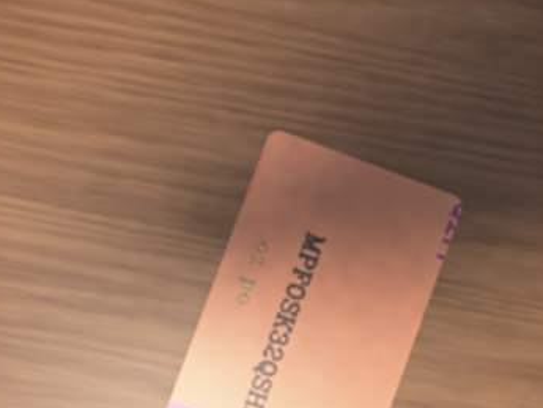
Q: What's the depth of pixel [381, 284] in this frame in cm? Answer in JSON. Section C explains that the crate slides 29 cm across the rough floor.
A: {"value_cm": 18.1}
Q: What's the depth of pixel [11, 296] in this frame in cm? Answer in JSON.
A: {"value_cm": 18.7}
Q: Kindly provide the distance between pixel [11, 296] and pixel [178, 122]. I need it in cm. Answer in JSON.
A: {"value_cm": 6.1}
